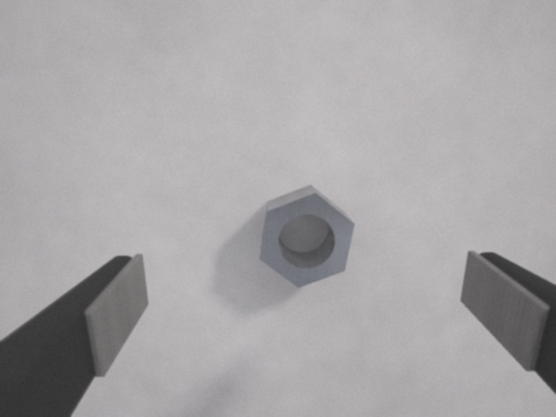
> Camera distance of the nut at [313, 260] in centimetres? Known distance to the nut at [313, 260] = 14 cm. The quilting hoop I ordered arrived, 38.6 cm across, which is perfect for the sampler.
14
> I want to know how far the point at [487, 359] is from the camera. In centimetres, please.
16.4
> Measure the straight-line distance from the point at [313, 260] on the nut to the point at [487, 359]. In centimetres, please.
9.7
